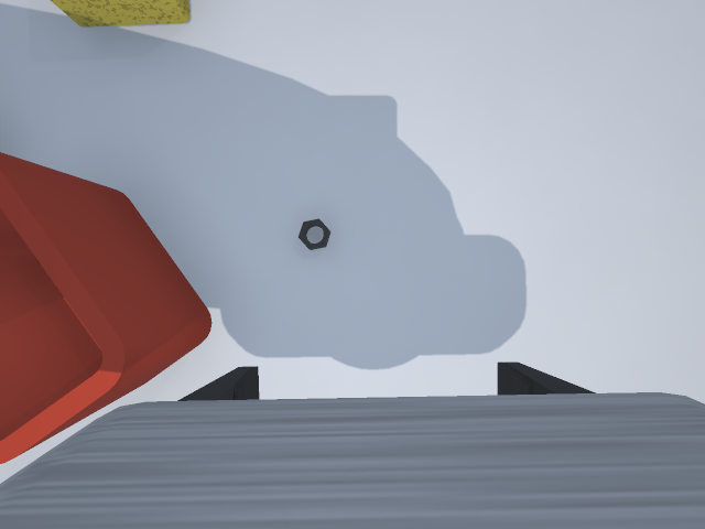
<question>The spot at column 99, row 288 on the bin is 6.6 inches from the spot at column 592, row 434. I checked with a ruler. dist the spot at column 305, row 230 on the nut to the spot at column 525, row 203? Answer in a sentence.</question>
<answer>It comes to 5.6 inches.</answer>
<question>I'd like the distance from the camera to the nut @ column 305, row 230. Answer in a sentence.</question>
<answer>The camera is 7.6 inches from the nut @ column 305, row 230.</answer>
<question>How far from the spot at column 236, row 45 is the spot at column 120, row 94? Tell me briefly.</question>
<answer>3.2 inches</answer>
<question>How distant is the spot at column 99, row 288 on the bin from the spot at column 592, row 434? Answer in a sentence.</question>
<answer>You said it's 6.6 inches.</answer>
